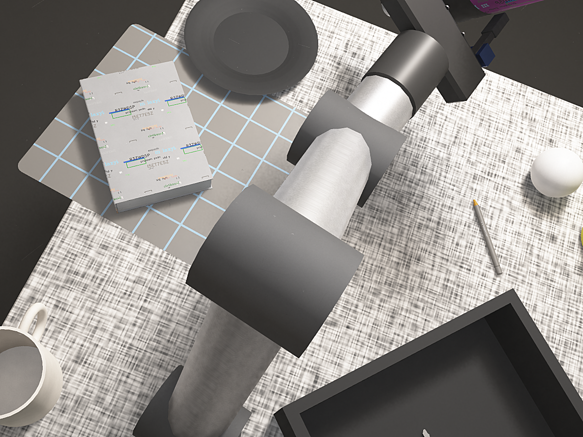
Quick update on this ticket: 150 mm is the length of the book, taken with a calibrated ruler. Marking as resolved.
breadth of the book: 101 mm
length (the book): 150 mm
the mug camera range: 588 mm
